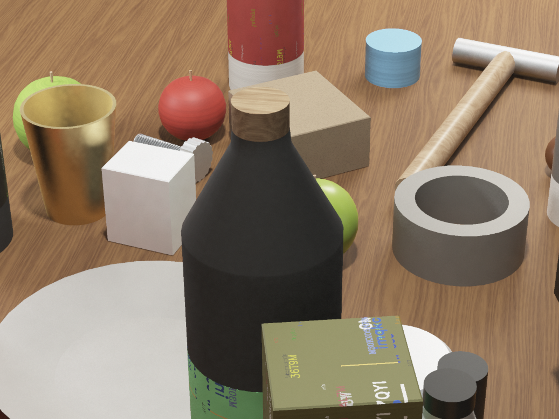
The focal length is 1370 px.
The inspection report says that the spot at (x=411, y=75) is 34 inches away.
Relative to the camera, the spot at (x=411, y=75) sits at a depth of 34 inches.
